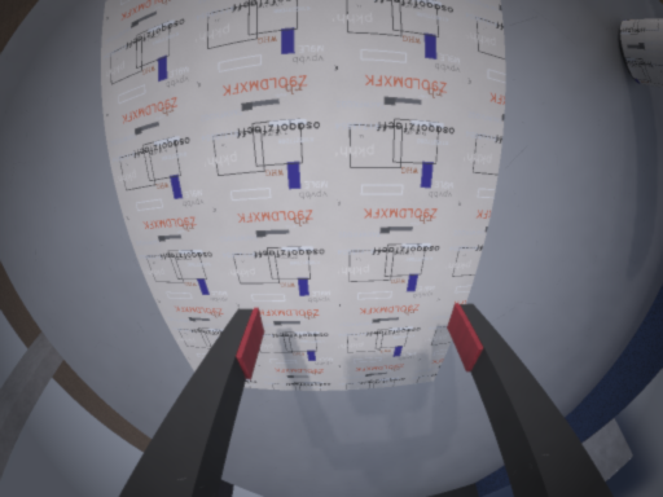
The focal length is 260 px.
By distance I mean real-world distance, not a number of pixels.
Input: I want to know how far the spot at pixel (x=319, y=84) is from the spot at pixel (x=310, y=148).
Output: 28 mm
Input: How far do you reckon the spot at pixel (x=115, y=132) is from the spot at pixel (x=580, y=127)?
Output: 269 mm
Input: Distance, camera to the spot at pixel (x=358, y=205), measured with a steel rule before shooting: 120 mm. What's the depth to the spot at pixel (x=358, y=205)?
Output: 120 mm
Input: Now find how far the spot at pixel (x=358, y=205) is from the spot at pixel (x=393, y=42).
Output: 78 mm
